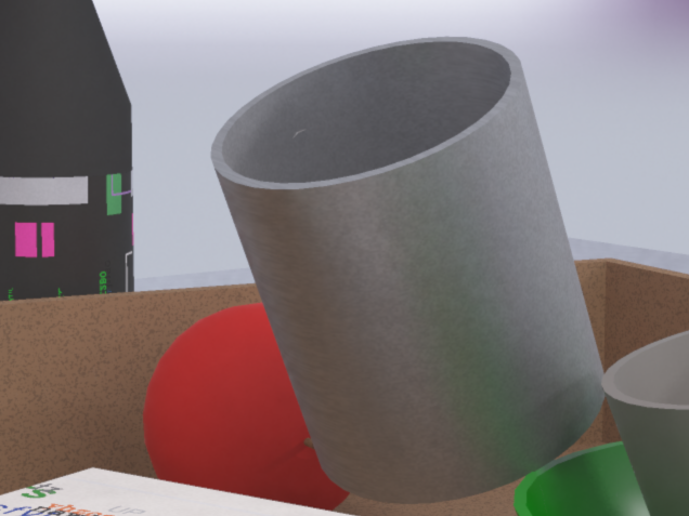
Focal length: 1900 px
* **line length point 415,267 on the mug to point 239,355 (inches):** 5.5
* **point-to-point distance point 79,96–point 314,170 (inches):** 6
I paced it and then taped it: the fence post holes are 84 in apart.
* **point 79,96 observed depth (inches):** 25.5
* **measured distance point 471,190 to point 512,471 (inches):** 3.1
